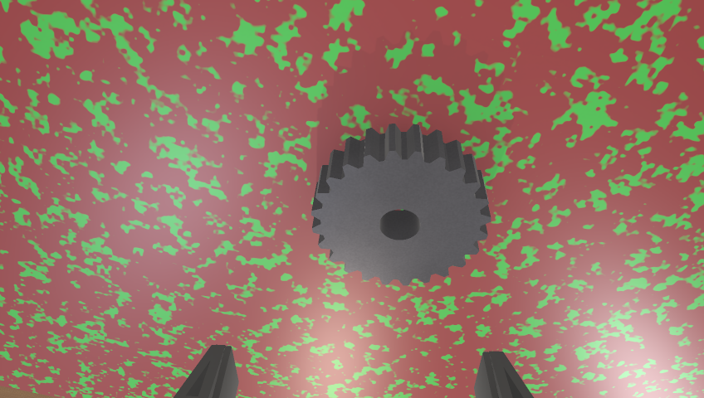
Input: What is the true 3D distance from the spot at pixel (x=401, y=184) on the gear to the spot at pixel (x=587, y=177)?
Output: 67 mm
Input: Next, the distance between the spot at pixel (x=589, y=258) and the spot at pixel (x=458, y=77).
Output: 96 mm
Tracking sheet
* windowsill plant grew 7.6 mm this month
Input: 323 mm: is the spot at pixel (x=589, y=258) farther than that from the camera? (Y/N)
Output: N
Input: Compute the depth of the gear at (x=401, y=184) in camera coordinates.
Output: 172 mm
